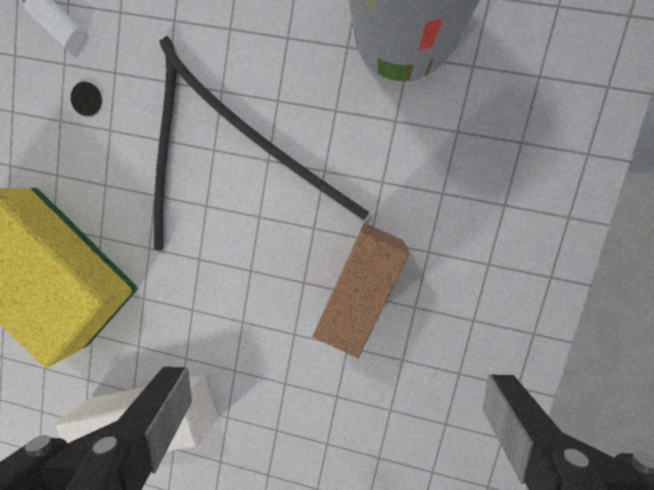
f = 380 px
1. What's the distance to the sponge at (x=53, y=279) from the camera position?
roughly 26 cm
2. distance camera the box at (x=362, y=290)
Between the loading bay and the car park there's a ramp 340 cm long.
roughly 21 cm
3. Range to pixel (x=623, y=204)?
roughly 101 cm
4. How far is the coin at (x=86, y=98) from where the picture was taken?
roughly 27 cm
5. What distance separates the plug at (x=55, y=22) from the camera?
roughly 26 cm
